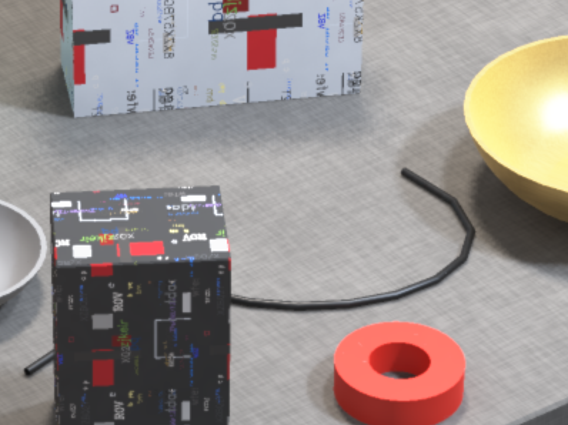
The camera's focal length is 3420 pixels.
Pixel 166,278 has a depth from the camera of 5.4 feet.
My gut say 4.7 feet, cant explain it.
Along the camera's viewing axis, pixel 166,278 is 5.4 feet out.
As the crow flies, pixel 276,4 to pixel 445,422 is 1.1 feet.
